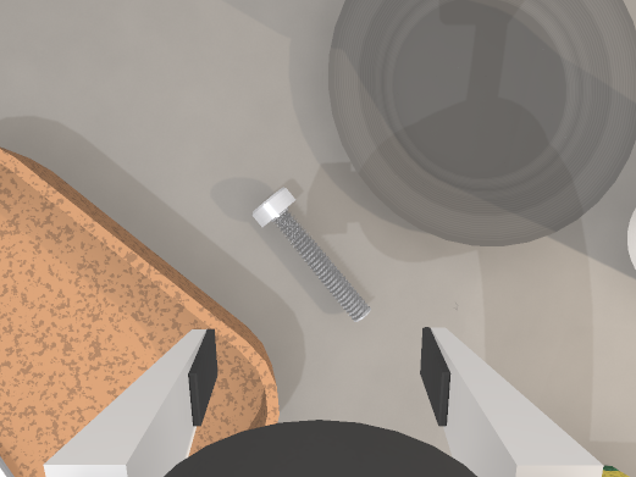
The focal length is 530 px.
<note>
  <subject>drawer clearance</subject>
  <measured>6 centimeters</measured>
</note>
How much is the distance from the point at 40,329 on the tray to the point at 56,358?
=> about 1.7 centimeters
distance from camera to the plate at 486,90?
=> about 30.1 centimeters
